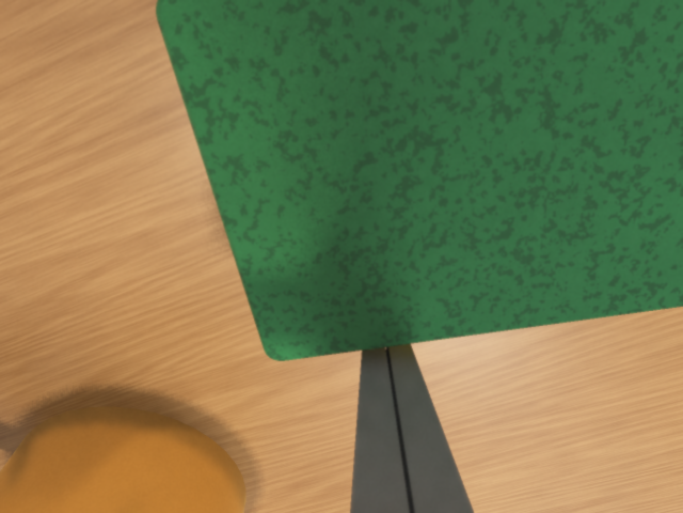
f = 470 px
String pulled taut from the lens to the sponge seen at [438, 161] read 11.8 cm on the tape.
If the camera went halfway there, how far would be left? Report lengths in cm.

5.9 cm

